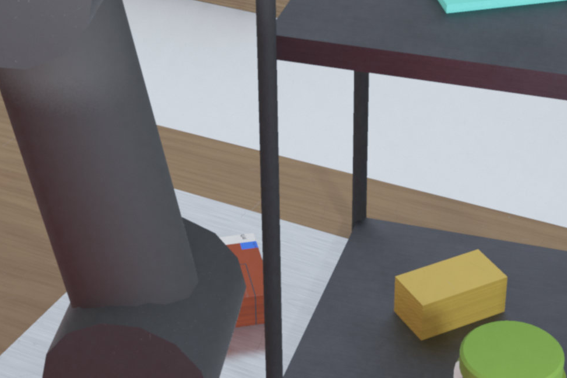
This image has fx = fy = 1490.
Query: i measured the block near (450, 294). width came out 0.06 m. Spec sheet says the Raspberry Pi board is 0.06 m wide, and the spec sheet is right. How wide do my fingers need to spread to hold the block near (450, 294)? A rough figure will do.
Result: 0.06 m.
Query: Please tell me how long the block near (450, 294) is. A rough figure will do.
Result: 0.1 m.
